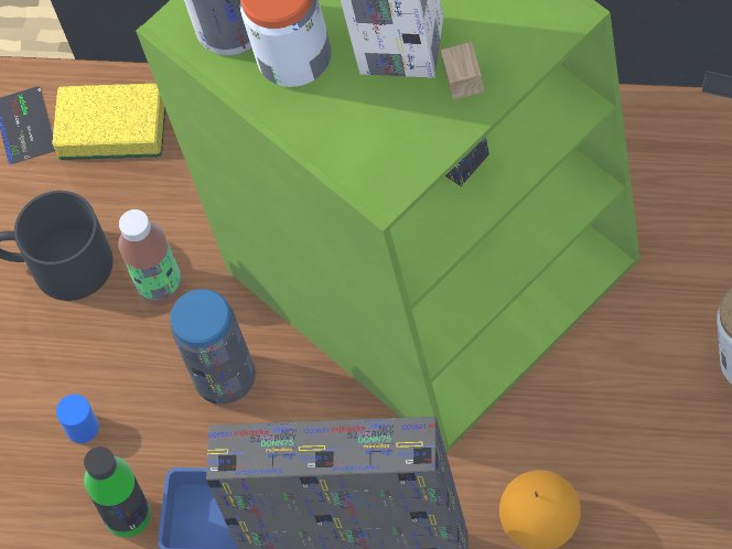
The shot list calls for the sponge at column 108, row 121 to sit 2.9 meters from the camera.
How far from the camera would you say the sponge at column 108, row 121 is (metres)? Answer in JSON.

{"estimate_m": 3.31}

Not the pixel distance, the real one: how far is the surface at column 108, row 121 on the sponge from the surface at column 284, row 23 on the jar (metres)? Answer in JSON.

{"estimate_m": 0.67}

